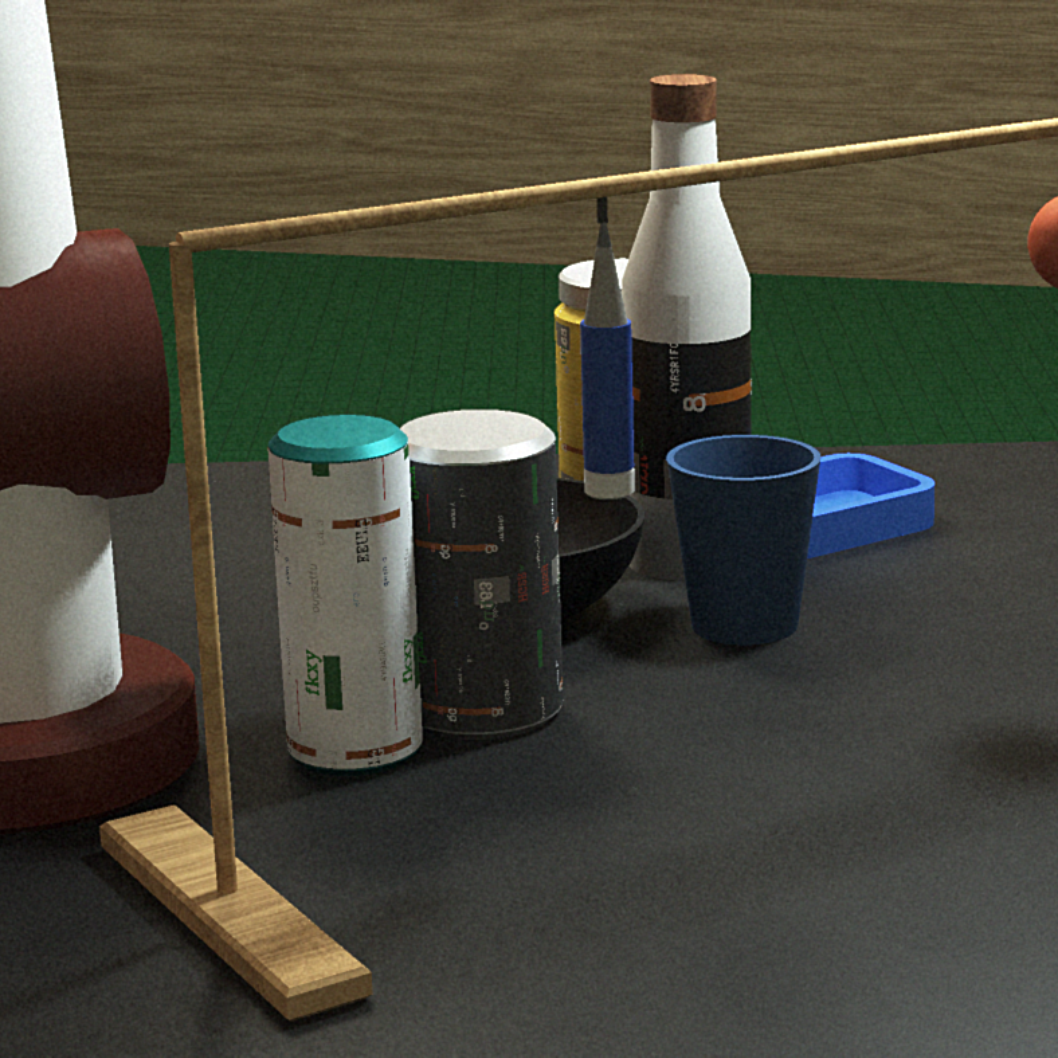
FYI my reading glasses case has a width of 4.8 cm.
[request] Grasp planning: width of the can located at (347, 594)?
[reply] About 5.2 cm.
